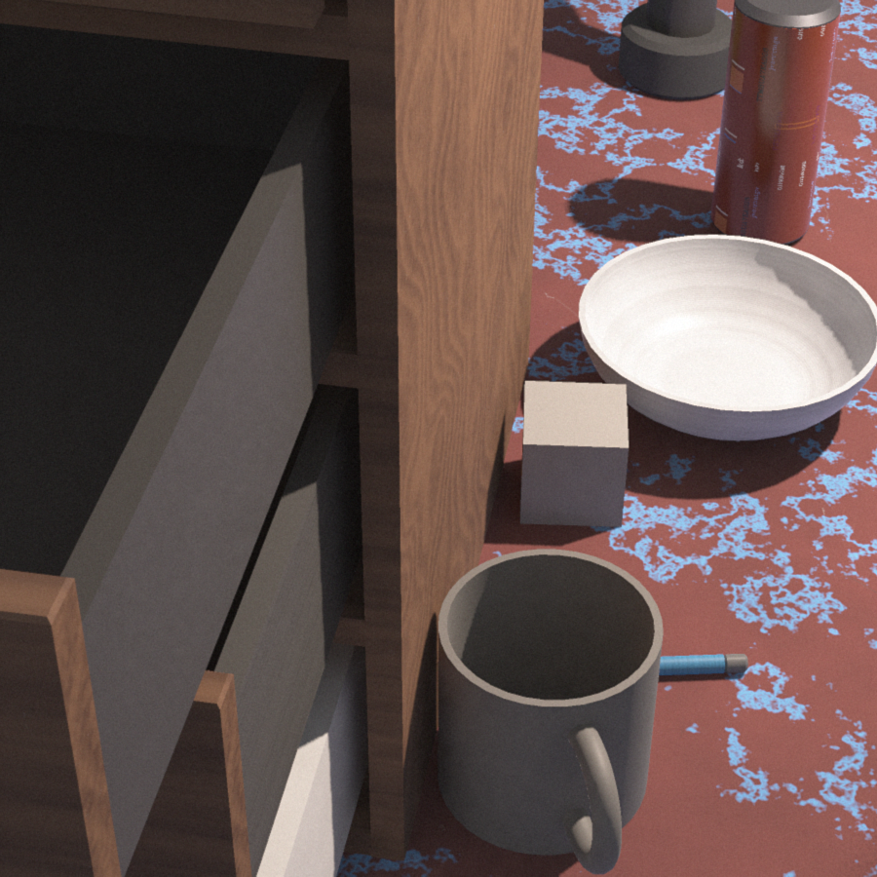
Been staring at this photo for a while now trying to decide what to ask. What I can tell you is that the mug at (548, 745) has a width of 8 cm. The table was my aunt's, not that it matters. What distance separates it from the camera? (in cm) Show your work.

Actual size ≈ 8.0 cm (your figure)
Endpoints: (439, 697), (653, 720)
Apparent size = √((653 - 439)² + (720 - 697)²) = 215 px
Focal length ≈ 1900 px
Distance from the camera = focal length · actual size / apparent size = 1900 · 8.0 / 215 = 70.7 cm
